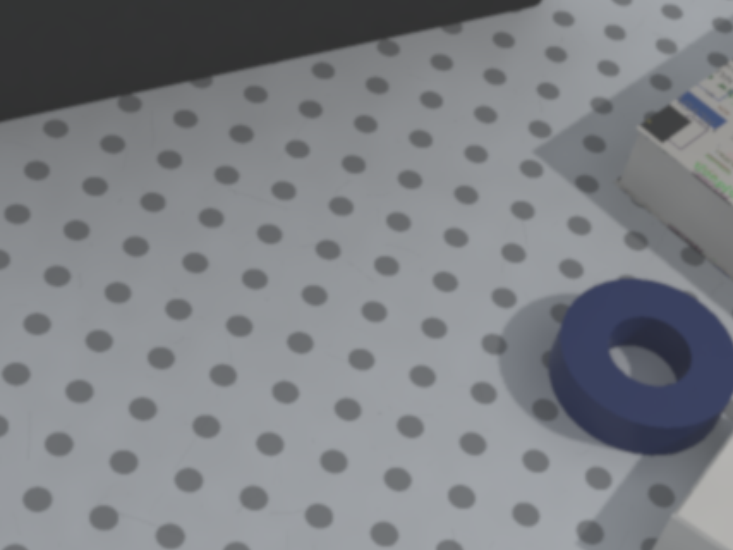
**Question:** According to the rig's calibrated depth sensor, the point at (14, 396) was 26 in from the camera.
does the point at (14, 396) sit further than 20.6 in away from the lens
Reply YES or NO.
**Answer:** YES

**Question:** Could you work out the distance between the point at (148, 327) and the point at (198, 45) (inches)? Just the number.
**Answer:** 5

